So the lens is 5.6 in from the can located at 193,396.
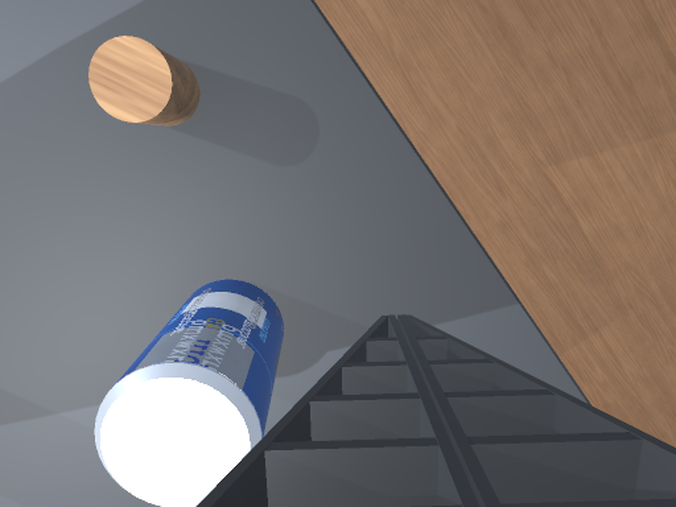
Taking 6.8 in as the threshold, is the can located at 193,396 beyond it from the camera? No.
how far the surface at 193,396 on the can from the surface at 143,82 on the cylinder Straight line: 4.5 in.
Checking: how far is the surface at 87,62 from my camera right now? 8.2 in.
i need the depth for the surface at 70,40 That's 8.1 in.
